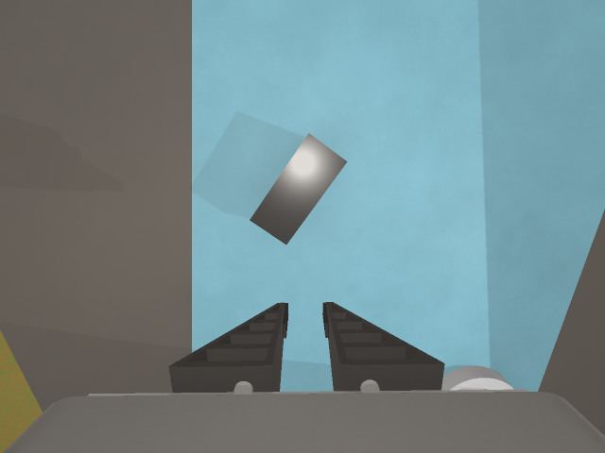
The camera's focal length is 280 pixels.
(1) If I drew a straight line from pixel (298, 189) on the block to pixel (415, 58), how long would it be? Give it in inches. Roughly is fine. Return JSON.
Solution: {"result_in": 6}
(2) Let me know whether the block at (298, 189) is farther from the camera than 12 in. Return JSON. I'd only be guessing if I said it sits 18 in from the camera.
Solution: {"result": false}
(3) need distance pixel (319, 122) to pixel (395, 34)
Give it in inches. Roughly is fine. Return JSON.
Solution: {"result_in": 4}
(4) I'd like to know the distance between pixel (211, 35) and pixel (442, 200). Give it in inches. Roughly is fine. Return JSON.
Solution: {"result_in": 10}
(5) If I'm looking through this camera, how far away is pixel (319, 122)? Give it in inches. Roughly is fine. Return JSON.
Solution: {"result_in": 10}
